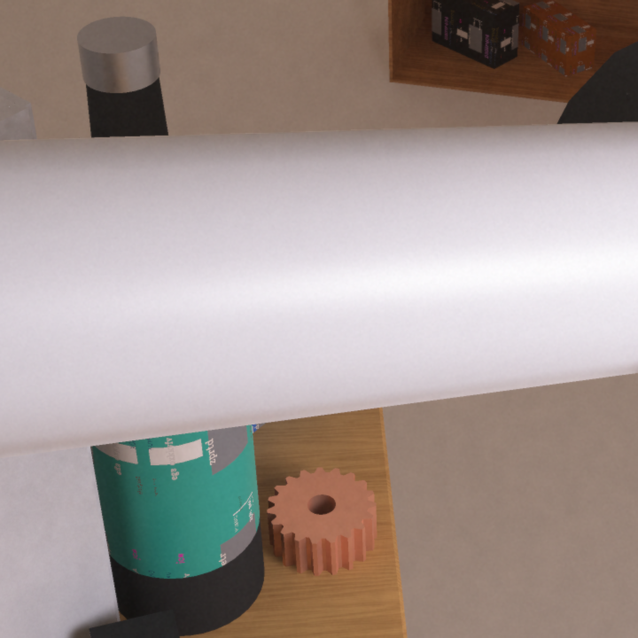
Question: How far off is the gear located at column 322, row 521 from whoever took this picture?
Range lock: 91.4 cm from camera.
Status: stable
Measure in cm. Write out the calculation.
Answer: Distance from the camera ≈ 91.4 cm (from the question)
There's nothing to calculate: the depth is 91.4 cm.
